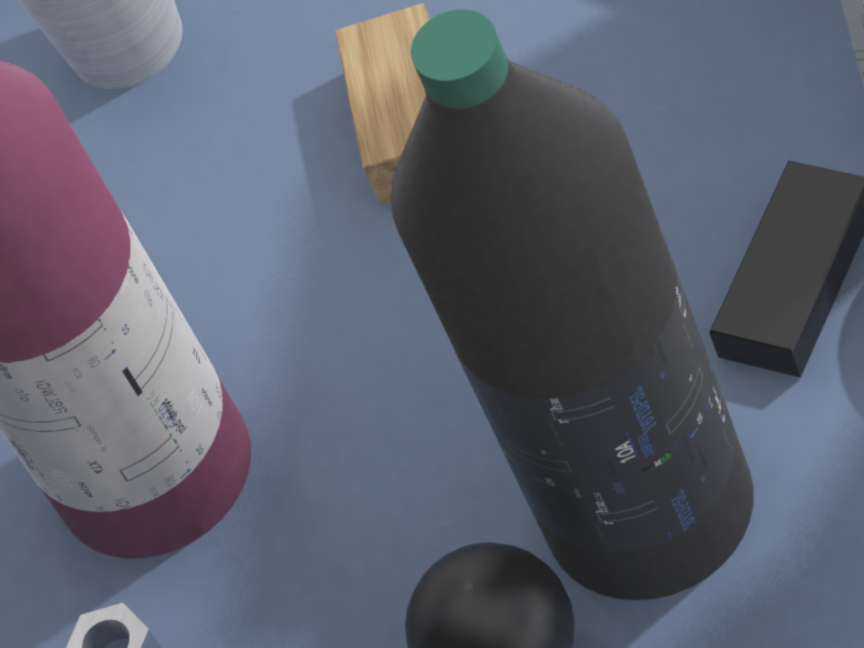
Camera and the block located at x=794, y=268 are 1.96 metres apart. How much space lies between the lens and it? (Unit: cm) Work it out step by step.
Depth ≈ 196.0 cm (as stated)
No estimate is needed, so the answer is 196.0 cm.
